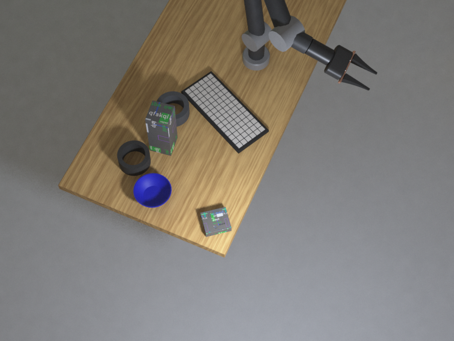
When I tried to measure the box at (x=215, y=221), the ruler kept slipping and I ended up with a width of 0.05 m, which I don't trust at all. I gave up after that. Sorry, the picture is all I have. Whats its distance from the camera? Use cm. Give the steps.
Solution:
Real span ≈ 8.2 cm
Edge pixels: (202, 224), (228, 218)
Span in the image = √((228 - 202)² + (224 - 218)²) = 27 px
Focal length ≈ 830 px
Depth = focal length × real span / span in the image = 830 × 8.2 / 27 = 252.1 cm
